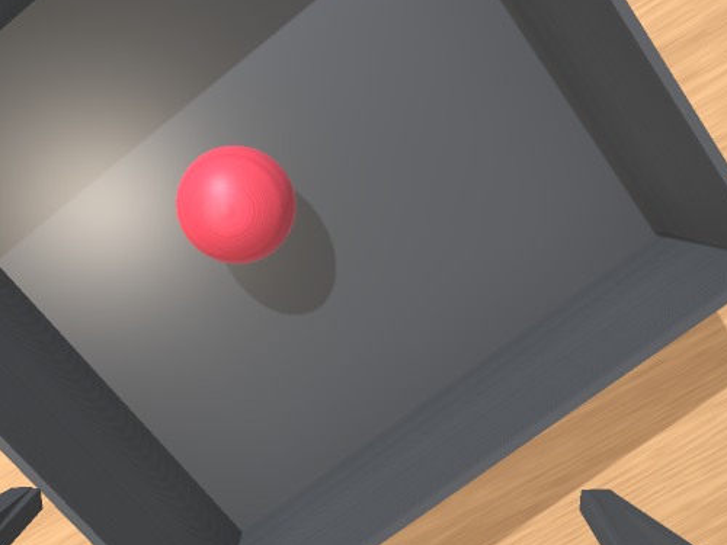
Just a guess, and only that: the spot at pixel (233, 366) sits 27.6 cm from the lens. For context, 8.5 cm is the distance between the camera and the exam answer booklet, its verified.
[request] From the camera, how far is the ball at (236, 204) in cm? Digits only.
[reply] 19.7
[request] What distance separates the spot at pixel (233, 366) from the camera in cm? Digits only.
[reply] 25.2
